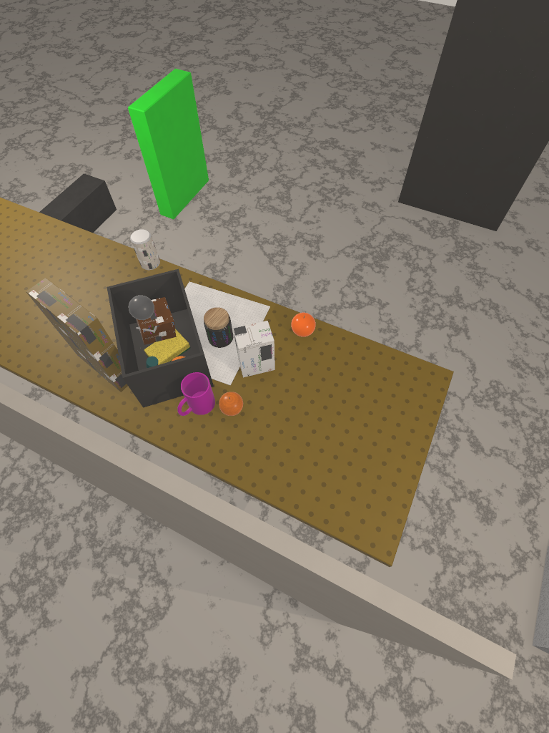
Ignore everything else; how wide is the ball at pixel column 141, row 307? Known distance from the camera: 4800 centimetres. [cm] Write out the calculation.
4800 centimetres can't be right, so I'll go by the picture.
Distance: about 108.6 cm
Endpoints: (129, 307), (154, 307)
Size in the image = 154 - 129 = 25 px
Focal length: about 410 px
True size = distance * size in the image / focal length = 108.6 * 25 / 410 = 6.6 cm
